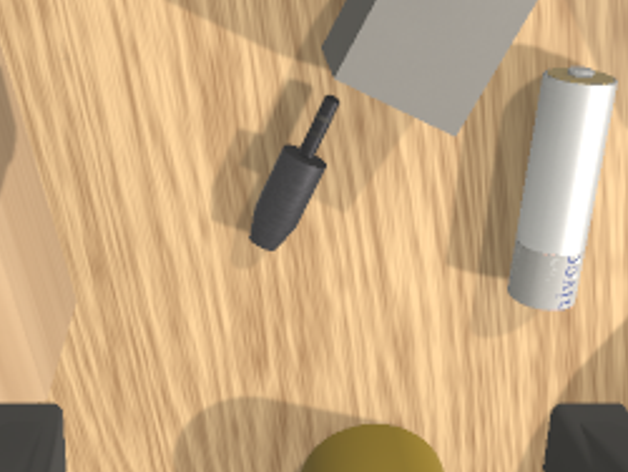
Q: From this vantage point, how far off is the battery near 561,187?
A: 20.2 cm
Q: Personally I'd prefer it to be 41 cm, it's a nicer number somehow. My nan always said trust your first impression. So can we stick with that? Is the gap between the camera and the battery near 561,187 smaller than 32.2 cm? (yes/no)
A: yes
